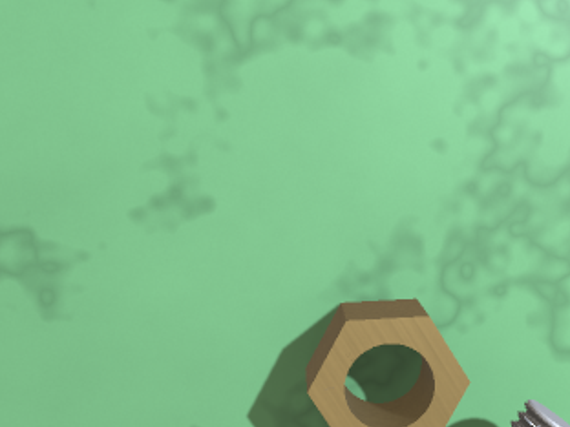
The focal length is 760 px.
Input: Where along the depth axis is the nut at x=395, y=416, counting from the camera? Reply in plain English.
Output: Roughly 211 millimeters.
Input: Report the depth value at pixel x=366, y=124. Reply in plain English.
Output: Maybe 213 millimeters.
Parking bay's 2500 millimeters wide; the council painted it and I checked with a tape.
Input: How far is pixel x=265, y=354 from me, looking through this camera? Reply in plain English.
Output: Depth: 221 millimeters.
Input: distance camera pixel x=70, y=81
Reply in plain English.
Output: The camera is 212 millimeters from pixel x=70, y=81.
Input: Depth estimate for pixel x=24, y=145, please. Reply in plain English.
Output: The camera is 214 millimeters from pixel x=24, y=145.
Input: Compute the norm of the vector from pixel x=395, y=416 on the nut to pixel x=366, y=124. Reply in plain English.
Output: It comes to 83 millimeters.
